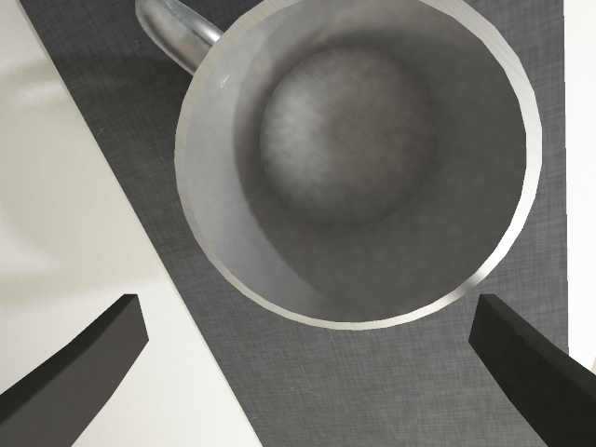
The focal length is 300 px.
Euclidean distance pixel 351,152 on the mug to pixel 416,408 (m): 0.19
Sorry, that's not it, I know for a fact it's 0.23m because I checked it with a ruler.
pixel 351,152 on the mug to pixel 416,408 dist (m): 0.23
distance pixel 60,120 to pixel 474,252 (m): 0.26
